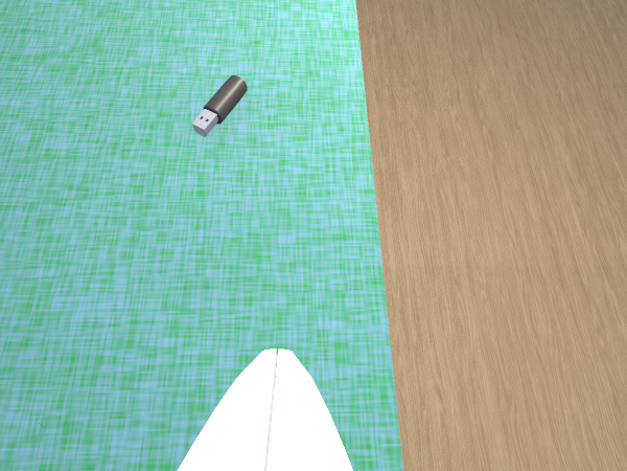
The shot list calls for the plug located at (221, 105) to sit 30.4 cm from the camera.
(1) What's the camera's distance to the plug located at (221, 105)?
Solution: 24.4 cm
